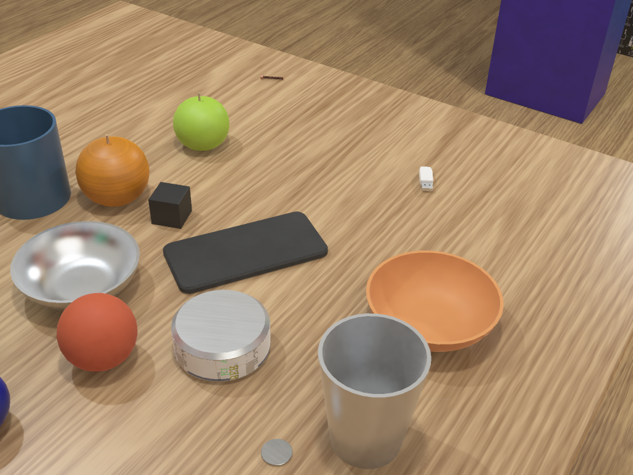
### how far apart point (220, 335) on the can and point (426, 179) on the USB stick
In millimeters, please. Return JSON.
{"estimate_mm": 345}

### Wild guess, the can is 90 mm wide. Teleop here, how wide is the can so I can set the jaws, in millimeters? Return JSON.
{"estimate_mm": 82}

